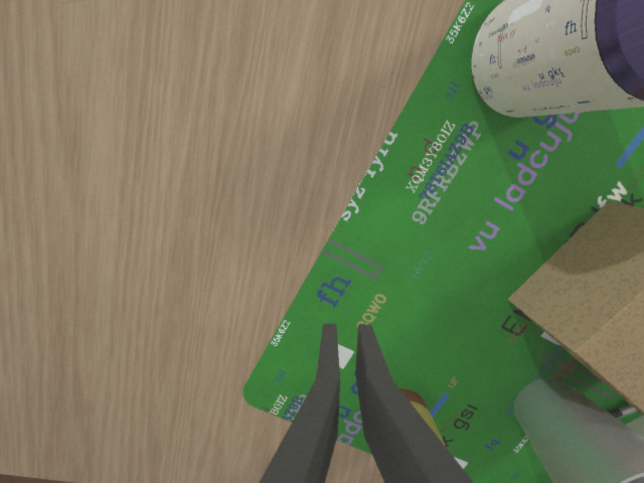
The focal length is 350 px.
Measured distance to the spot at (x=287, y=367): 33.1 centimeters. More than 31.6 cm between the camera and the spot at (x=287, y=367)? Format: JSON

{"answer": true}

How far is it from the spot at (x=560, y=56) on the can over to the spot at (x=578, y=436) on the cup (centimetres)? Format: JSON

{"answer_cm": 28.2}

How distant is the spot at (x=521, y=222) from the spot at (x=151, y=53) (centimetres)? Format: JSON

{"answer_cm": 31.9}

